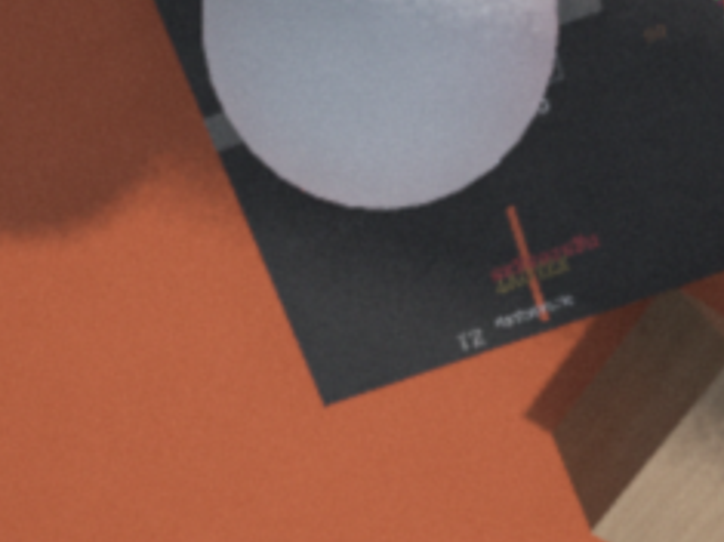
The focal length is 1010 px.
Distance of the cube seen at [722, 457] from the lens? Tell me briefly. 21.7 cm.
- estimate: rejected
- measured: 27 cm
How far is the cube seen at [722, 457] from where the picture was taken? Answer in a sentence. The camera is 27 cm from the cube seen at [722, 457].
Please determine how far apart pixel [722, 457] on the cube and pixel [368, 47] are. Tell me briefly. Straight line: 15.1 cm.
